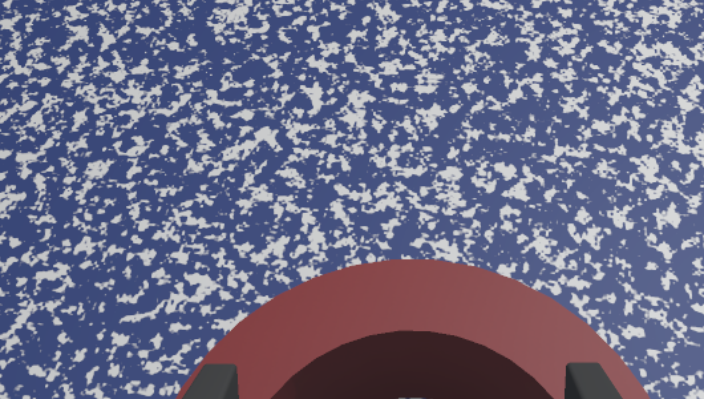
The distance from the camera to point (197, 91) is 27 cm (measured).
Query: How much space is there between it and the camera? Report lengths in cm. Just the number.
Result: 27
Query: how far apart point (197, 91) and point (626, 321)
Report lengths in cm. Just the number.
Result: 15.1
